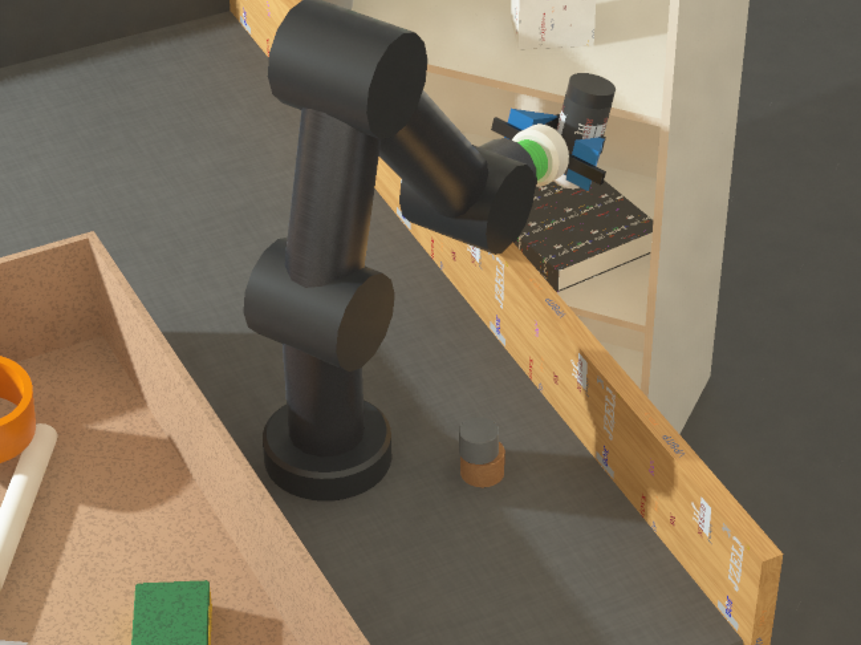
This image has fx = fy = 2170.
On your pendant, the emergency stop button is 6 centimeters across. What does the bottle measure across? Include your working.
Depth ≈ 215.7 cm
Edges: (561, 108), (607, 120)
Size in the image = √((607 − 561)² + (120 − 108)²) = 48 px
Real size = depth × size in the image / focal length = 215.7 × 48 / 2170 = 4.8 cm
